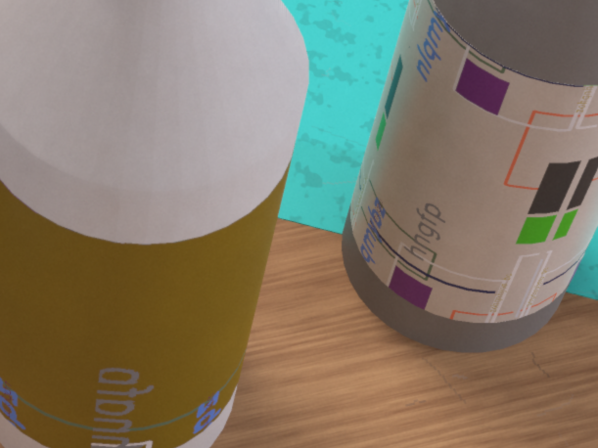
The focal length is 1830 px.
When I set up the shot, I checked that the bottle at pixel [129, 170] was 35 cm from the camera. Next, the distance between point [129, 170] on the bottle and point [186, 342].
6.5 cm
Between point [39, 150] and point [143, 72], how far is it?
2.7 cm
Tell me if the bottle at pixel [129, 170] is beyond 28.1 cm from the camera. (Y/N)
Y
